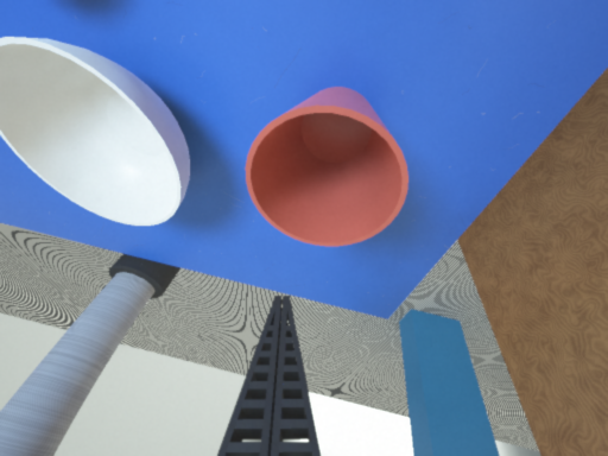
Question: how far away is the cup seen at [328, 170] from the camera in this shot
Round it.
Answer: 0.21 metres

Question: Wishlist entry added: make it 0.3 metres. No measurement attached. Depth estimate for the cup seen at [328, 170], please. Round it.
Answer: 0.21 metres

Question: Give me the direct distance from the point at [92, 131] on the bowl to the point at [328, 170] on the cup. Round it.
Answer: 0.22 metres

